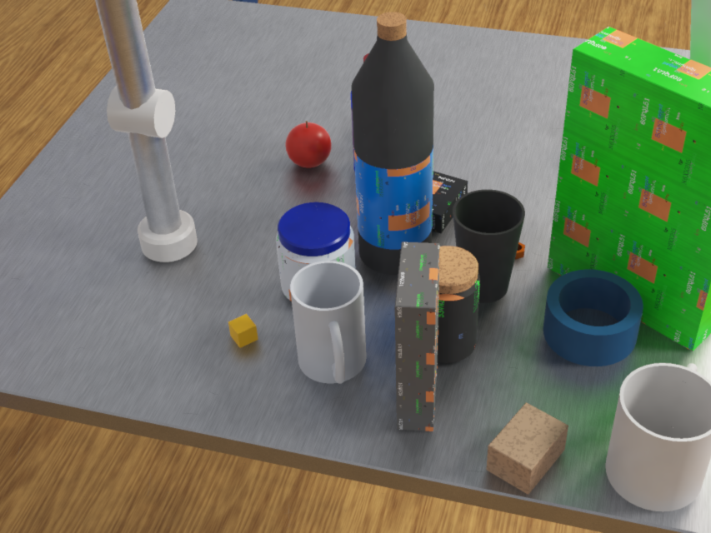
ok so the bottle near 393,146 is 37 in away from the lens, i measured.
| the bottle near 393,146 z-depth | 37 in |
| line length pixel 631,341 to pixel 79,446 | 44 in |
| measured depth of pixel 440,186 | 44 in |
